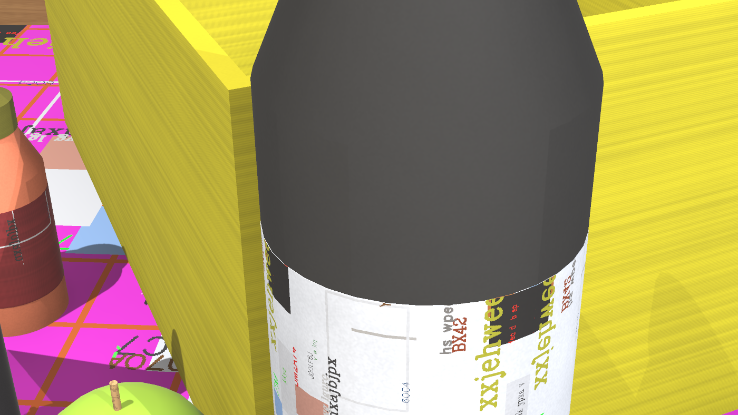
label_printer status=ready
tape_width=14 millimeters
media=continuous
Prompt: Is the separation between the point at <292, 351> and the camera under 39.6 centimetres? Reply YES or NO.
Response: YES.

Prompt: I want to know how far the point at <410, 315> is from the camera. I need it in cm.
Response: 21.7 centimetres.

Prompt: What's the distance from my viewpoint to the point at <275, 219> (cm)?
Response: 22.8 centimetres.

